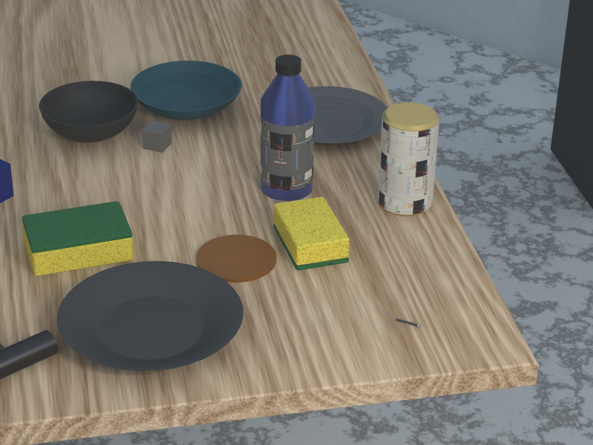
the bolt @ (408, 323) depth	1.49 m
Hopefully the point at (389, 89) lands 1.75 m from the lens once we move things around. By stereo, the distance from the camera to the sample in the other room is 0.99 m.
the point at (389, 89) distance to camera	4.01 m
